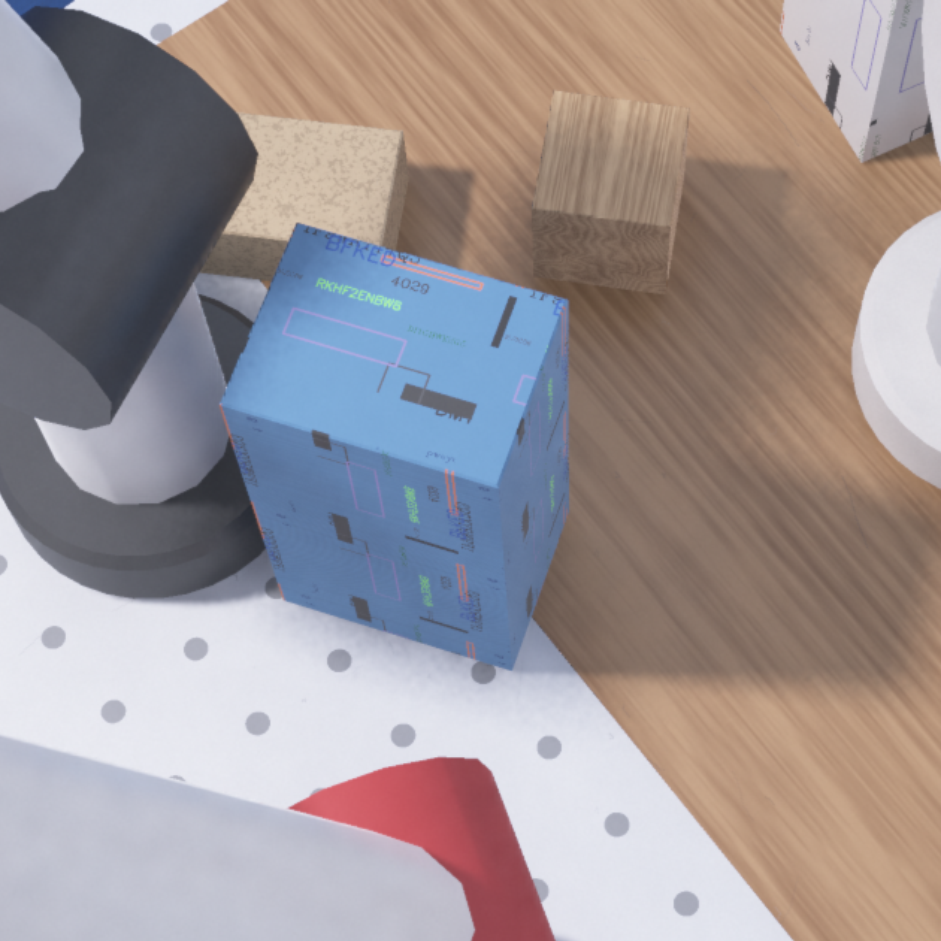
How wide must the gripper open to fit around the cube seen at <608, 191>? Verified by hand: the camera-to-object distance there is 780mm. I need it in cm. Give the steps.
Depth = 78.0 cm (given)
Edge pixels: (536, 182), (679, 201)
Span in the image = sqrt((679 - 536)^2 + (201 - 182)^2) = 144 px
Focal length: about 2280 px
True span = depth * span in the image / focal length = 78.0 * 144 / 2280 = 4.9 cm
